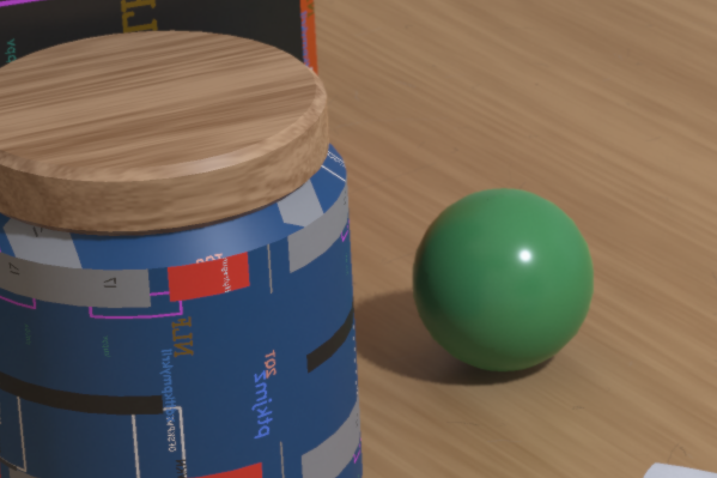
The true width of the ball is 4.2cm.
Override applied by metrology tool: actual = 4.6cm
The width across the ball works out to 4.6cm.
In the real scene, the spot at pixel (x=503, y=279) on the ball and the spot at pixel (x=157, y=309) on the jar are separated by 13cm, point to point.
